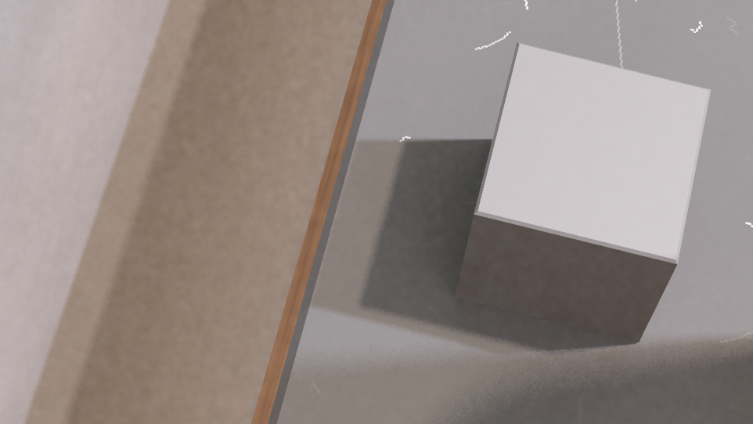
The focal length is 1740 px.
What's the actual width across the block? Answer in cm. Approximately 4.1 cm.
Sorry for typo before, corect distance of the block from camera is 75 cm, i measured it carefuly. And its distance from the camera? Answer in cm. 75 cm.
